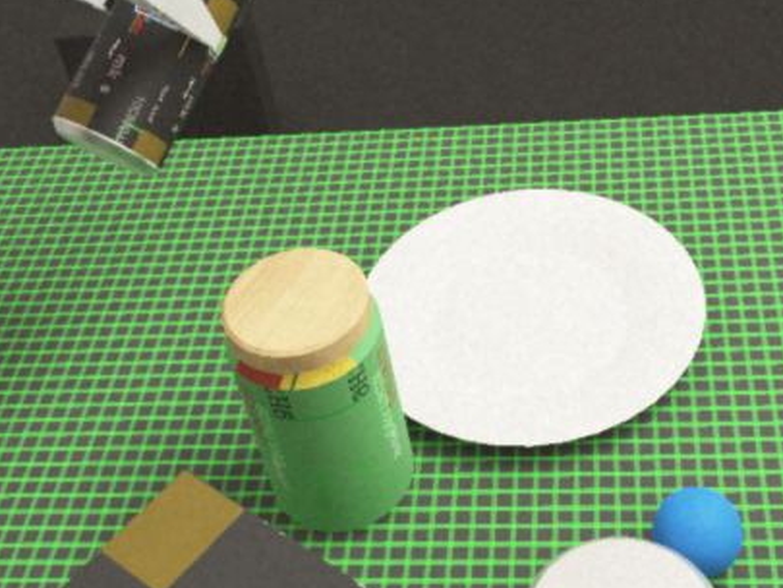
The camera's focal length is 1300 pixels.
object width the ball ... 1.5 inches.
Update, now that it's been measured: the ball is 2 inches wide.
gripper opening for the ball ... 2 inches.
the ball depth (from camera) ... 30.1 inches.
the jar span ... 7.5 inches.
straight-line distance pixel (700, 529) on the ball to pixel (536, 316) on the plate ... 9.7 inches.
